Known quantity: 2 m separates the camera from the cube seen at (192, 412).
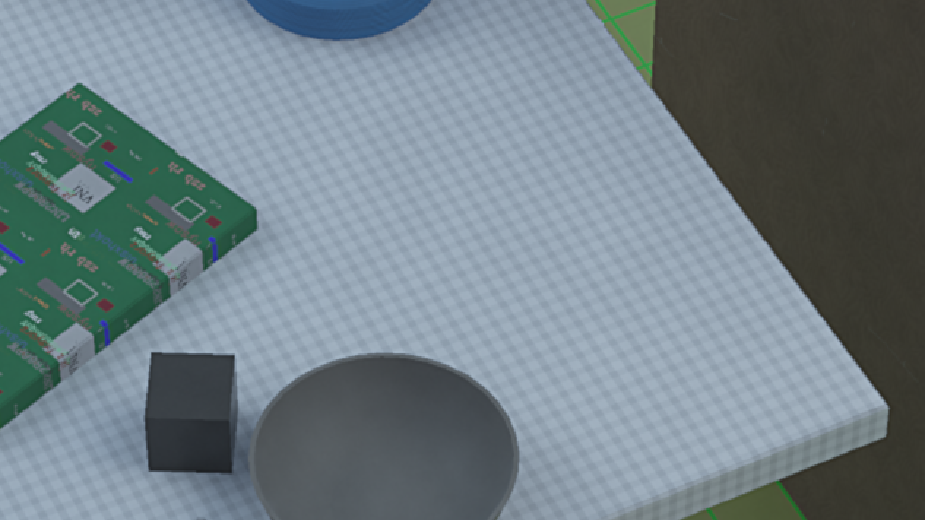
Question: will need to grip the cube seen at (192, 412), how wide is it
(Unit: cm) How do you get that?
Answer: Depth = 200.0 cm (your figure)
Opposite edges: (145, 412), (237, 412)
Apparent size = 237 − 145 = 92 px
Focal length ≈ 4450 px
Real size = depth × apparent size / focal length = 200.0 × 92 / 4450 = 4.1 cm
